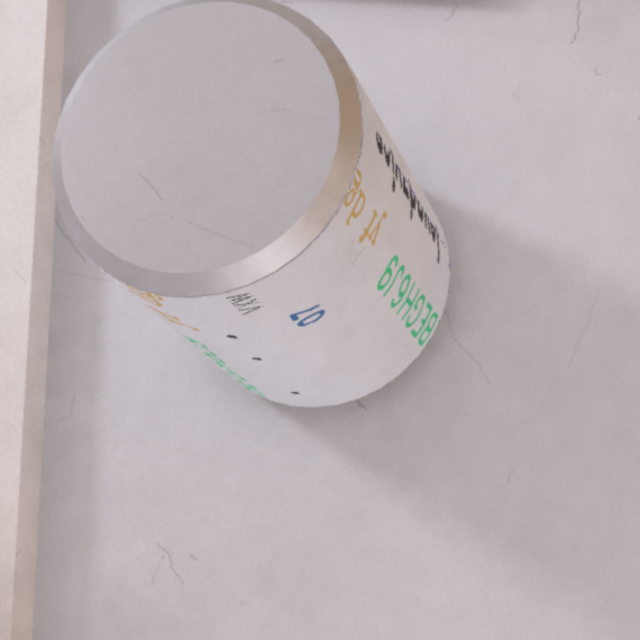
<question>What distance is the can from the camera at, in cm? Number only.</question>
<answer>36.7</answer>
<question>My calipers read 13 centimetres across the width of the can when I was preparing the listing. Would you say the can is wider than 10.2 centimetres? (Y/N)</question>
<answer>Y</answer>
